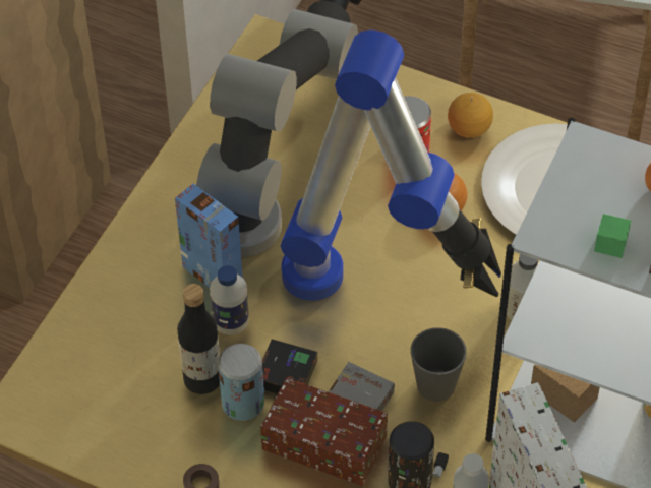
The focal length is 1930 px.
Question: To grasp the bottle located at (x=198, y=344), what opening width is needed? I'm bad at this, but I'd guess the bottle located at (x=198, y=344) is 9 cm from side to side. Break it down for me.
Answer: Depth ≈ 290.0 cm
Endpoints: (179, 341), (217, 336)
Size in pixels = √((217 − 179)² + (341 − 336)²) = 38 px
True size = depth × size in pixels / focal length = 290.0 × 38 / 1930 = 5.7 cm
